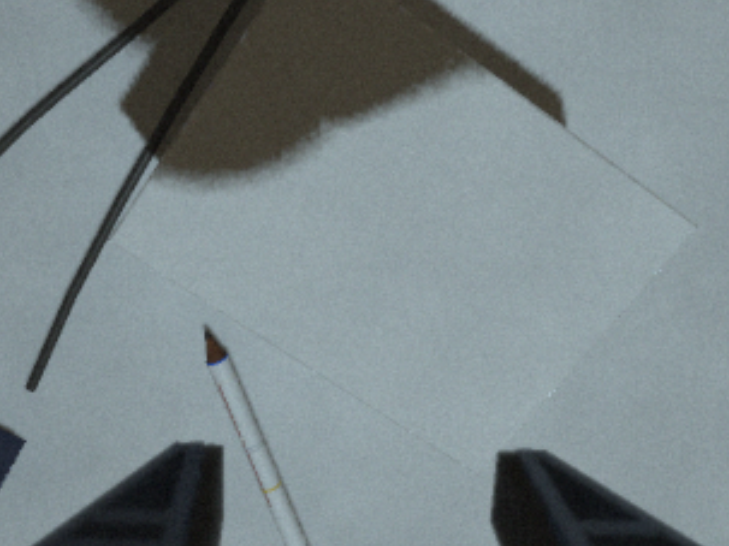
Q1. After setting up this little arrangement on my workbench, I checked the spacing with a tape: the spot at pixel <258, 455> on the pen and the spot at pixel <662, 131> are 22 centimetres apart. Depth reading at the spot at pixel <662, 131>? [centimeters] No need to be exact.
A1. 32 centimetres.

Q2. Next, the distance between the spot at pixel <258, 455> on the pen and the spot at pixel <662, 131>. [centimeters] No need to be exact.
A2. It comes to 22 centimetres.

